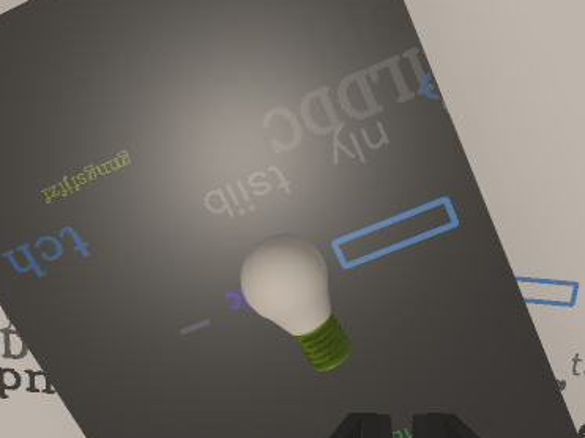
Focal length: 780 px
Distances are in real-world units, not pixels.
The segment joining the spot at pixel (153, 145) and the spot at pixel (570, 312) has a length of 154 millimetres.
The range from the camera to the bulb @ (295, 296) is 217 millimetres.
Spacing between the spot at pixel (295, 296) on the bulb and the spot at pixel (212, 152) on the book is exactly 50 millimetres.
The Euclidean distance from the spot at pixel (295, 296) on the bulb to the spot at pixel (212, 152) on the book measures 50 millimetres.
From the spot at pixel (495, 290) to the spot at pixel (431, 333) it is 25 millimetres.
